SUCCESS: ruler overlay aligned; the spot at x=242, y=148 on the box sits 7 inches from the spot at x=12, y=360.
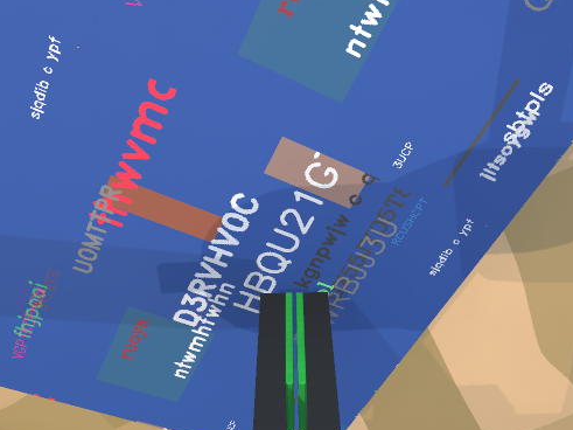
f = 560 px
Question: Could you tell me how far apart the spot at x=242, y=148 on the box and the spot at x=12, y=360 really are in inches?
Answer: 7 inches.

